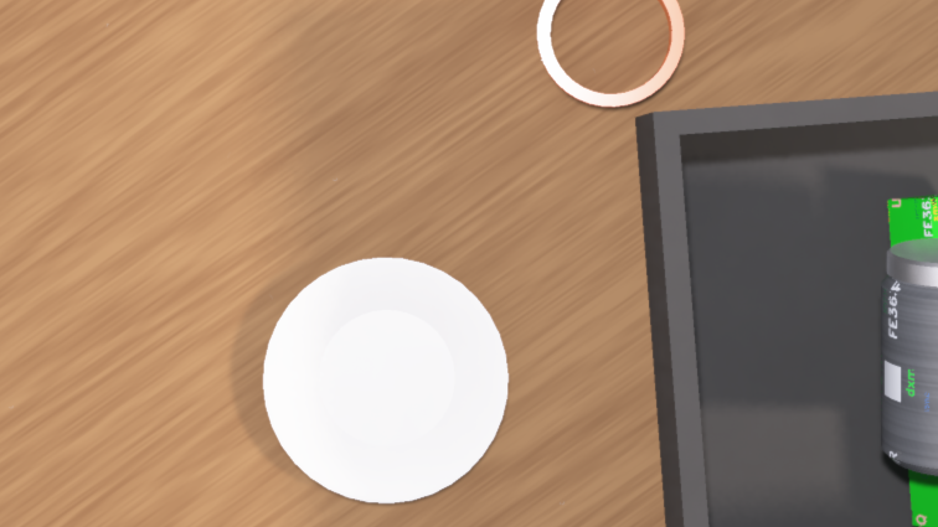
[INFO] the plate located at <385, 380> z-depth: 4.3ft
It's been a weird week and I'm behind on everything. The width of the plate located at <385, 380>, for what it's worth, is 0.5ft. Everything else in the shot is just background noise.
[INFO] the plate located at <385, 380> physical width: 0.5ft
